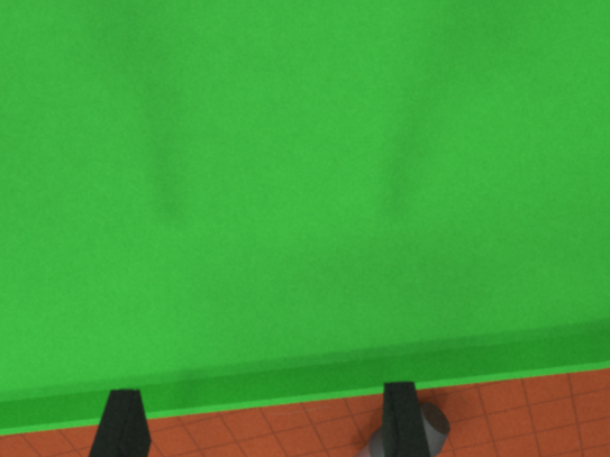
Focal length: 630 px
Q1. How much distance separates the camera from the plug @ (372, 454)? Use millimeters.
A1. Roughly 198 millimetres.

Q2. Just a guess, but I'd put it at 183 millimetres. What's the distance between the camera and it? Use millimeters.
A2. I'd say 198 millimetres.

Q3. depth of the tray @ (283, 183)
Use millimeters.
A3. It's about 157 millimetres away.

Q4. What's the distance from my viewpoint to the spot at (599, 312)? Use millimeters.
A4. Maybe 178 millimetres.

